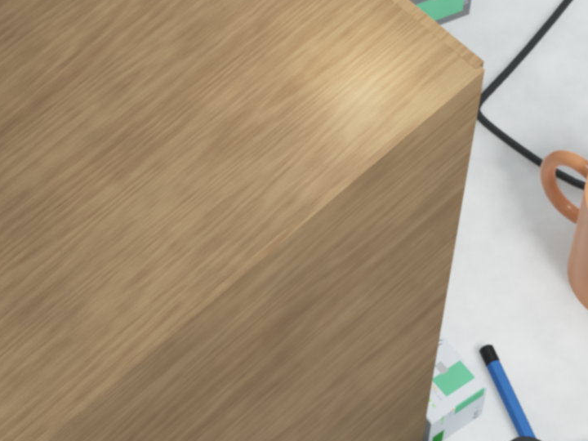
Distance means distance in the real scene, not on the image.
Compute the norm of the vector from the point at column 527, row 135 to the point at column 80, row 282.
about 0.63 m
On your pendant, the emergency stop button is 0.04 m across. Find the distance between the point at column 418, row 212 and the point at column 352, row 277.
about 0.05 m
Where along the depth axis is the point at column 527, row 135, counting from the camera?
about 2.03 m
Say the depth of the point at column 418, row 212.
about 1.6 m
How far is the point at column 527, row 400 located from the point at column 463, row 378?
about 0.06 m
